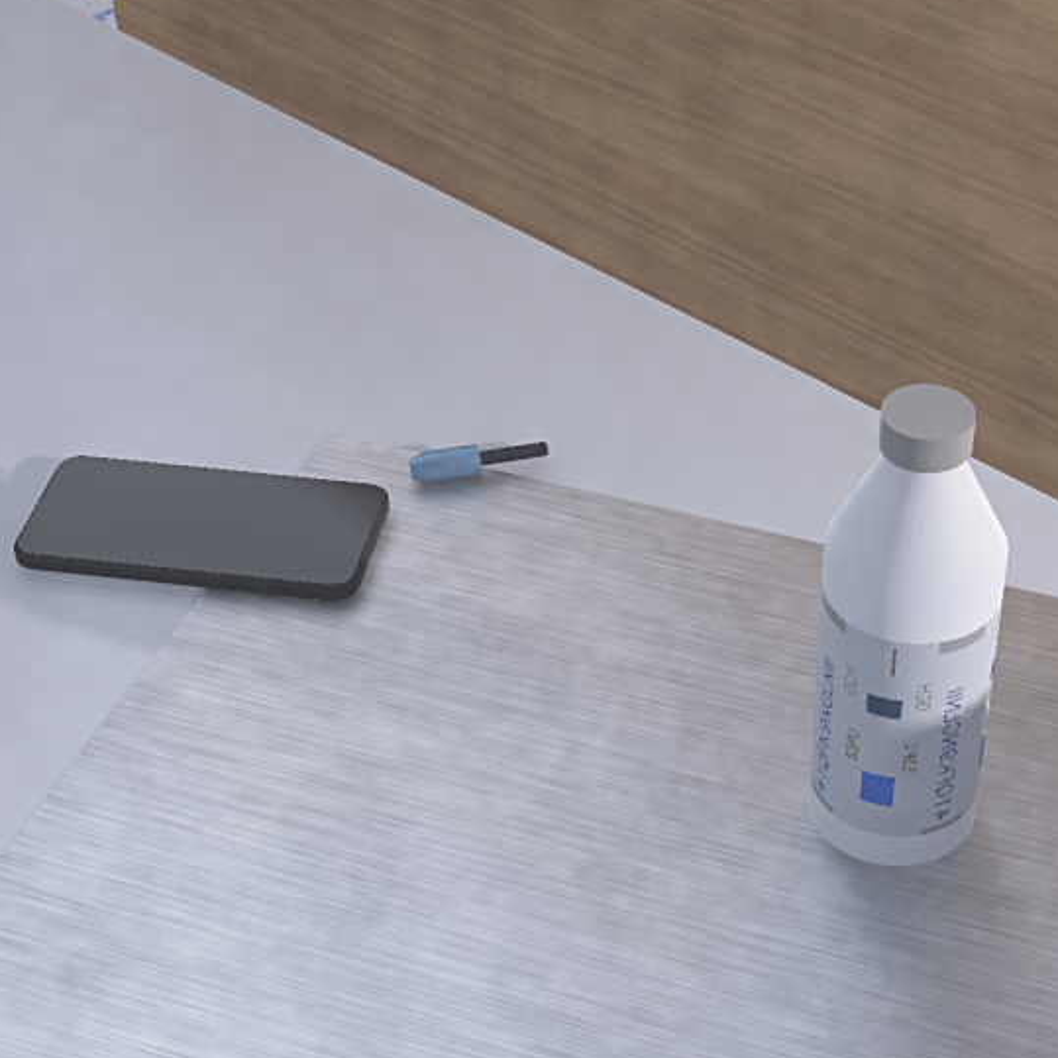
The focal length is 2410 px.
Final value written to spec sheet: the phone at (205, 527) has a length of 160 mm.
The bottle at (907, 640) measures 65 mm across.
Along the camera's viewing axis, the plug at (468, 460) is 1125 mm out.
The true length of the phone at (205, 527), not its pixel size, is 160 mm.
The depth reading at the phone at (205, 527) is 1092 mm.
